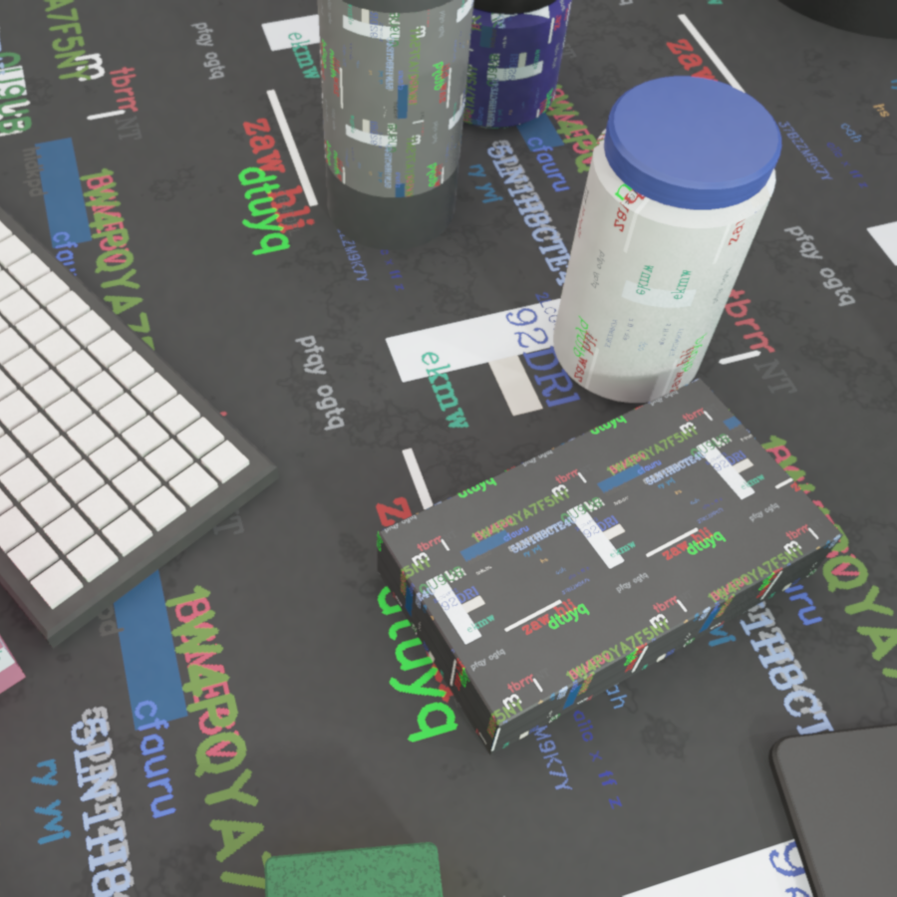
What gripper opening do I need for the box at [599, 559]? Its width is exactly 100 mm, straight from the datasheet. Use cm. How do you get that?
Physical span = 10.0 cm (as stated)
Answer: 10.0 cm
